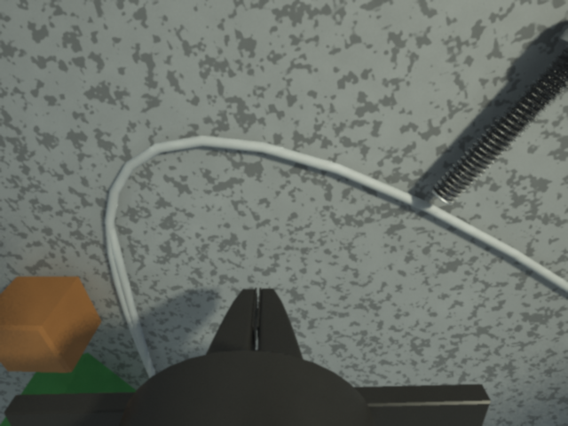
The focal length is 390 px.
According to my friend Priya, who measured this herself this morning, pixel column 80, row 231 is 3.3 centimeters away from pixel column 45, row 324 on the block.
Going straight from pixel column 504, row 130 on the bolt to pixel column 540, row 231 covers 4.5 centimeters.
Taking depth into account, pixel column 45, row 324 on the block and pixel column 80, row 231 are 3.3 centimeters apart.
